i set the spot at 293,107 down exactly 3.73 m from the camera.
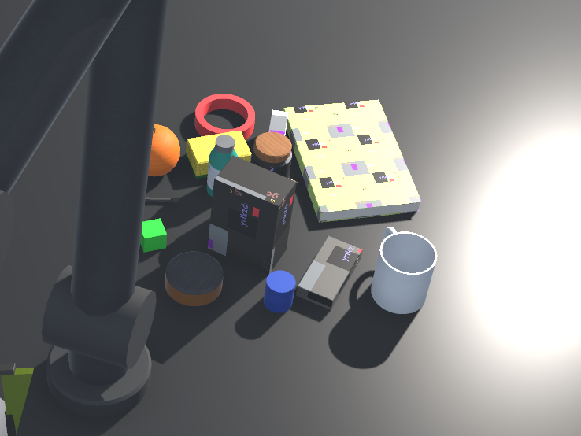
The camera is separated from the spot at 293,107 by 3.73 m.
